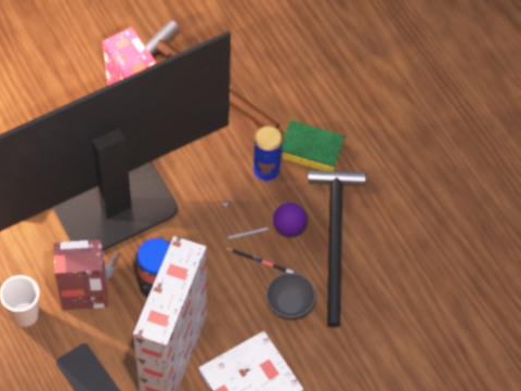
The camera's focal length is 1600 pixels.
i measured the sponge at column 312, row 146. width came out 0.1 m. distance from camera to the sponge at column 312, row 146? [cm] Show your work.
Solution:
Physical size ≈ 10.0 cm (from the question)
Edges: (306, 165), (317, 128)
Apparent size = √((317 − 306)² + (165 − 128)²) = 39 px
Distance from the camera = focal length × physical size / apparent size = 1600 × 10.0 / 39 = 410.3 cm
